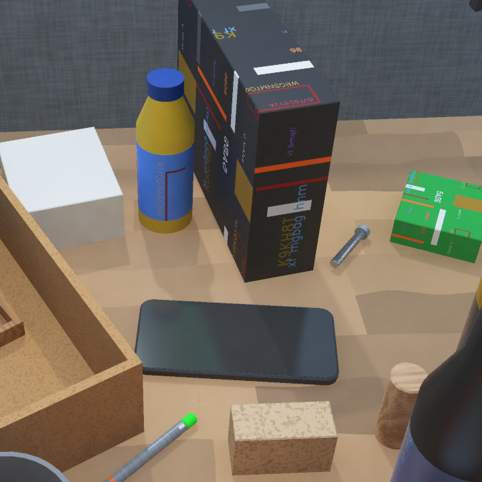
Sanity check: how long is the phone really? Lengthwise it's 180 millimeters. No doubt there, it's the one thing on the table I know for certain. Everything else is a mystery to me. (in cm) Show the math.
Physical span = 18.0 cm (as stated)
No estimate is needed, so the answer is 18.0 cm.
